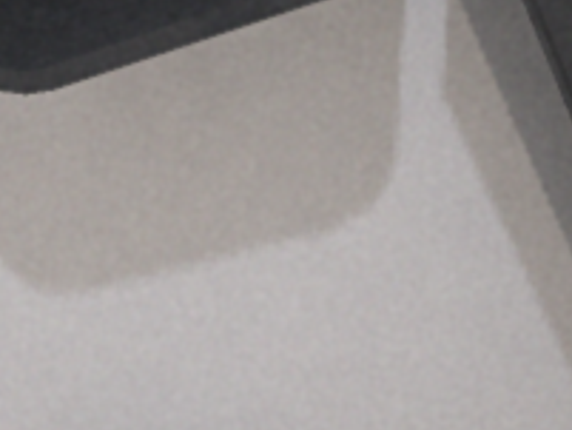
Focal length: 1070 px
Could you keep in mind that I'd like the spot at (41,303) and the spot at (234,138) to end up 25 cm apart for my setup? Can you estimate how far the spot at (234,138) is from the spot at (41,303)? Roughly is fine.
6 cm

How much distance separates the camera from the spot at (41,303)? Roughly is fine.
23 cm

